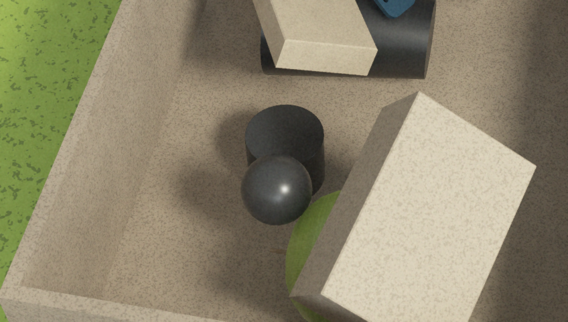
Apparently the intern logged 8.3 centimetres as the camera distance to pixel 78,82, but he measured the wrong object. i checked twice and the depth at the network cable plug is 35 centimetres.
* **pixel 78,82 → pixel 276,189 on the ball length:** 23.1 centimetres
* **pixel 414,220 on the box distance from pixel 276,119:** 17.3 centimetres
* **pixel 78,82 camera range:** 78.9 centimetres
